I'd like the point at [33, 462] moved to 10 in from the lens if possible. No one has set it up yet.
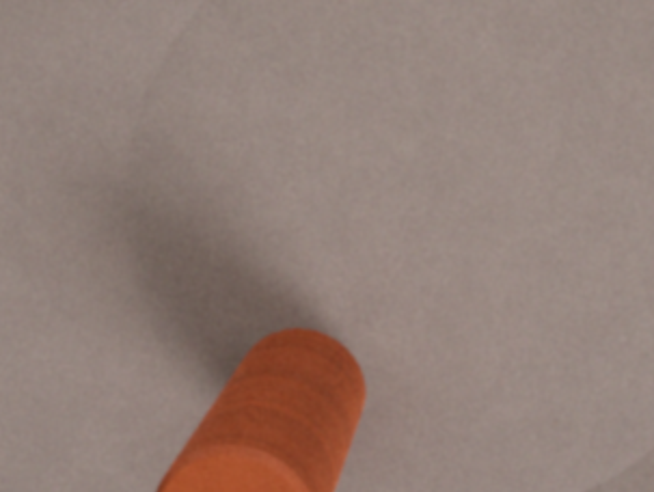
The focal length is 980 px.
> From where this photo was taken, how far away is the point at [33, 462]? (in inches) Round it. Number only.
9
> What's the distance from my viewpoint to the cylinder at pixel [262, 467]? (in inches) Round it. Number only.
7
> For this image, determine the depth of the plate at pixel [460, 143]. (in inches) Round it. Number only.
8
